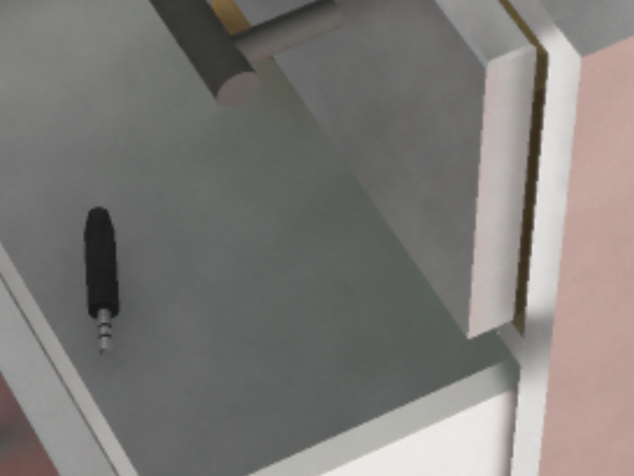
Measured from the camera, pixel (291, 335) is 87.8 cm away.
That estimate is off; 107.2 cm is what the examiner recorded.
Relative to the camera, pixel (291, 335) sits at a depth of 107.2 cm.
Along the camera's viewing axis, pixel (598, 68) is 79.6 cm out.
